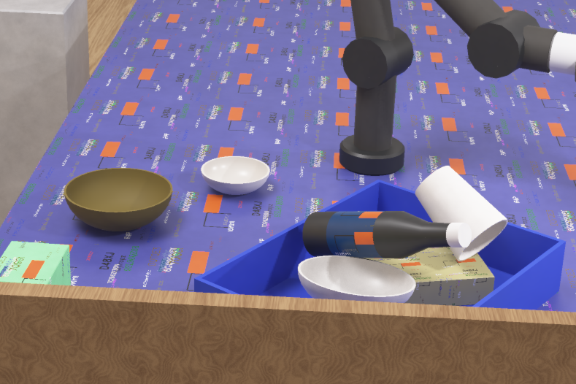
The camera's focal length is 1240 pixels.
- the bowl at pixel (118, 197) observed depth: 1.86 m.
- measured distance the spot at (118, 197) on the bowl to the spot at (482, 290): 0.58 m.
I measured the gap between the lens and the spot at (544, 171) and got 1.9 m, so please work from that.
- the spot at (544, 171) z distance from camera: 1.9 m.
